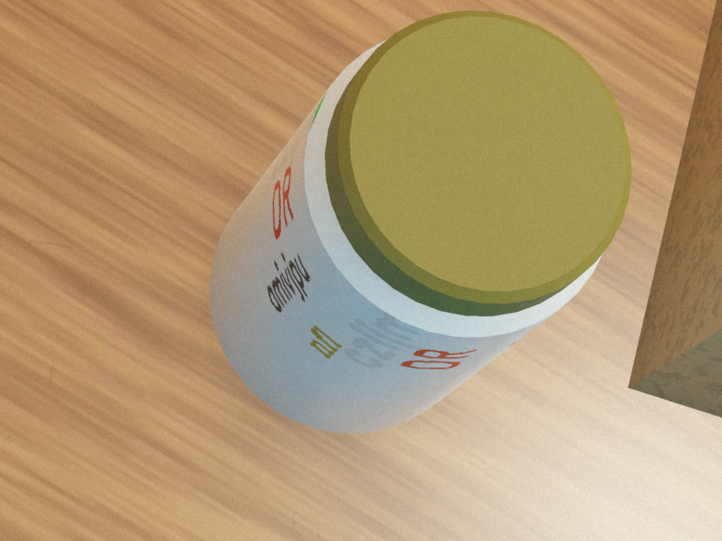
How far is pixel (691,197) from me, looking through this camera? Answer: I'd estimate 70 cm.
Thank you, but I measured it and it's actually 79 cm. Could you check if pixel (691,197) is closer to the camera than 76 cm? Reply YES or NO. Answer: NO
